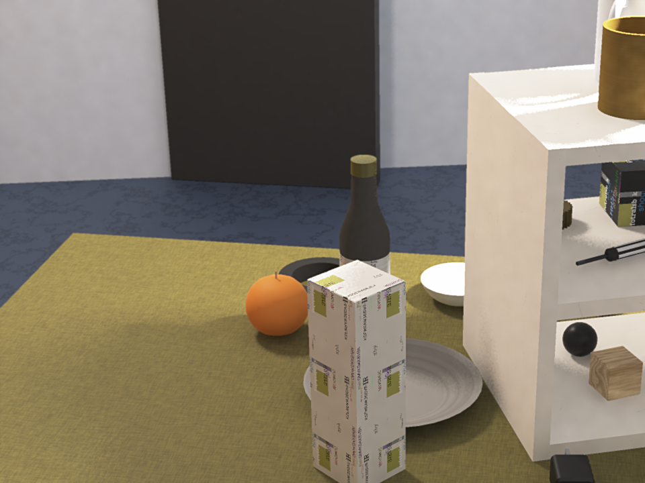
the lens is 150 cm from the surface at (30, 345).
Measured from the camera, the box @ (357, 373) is 115.2 cm away.
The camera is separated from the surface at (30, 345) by 150 cm.
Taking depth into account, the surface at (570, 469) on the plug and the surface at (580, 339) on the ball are 23.8 cm apart.
